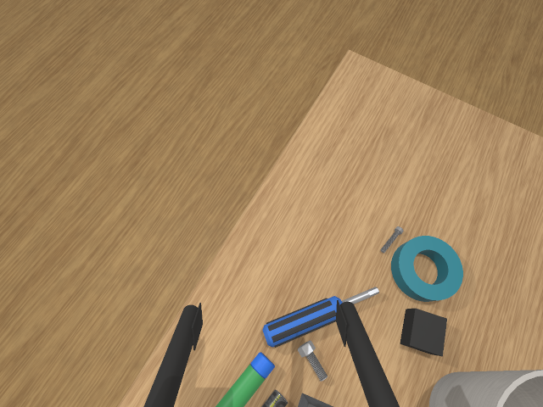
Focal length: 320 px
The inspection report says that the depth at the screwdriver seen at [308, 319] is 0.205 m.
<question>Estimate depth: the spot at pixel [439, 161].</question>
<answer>About 0.266 m.</answer>
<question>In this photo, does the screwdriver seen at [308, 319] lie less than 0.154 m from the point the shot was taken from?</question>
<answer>Nope.</answer>
